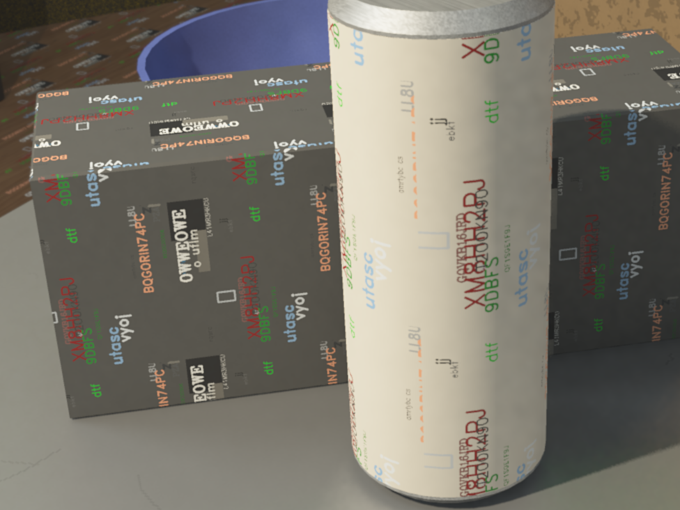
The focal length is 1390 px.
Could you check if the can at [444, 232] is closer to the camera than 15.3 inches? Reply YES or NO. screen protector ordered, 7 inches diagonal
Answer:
YES
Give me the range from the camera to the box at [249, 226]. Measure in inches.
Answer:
15.4 inches
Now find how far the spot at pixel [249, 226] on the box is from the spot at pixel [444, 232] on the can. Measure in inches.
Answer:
3.3 inches
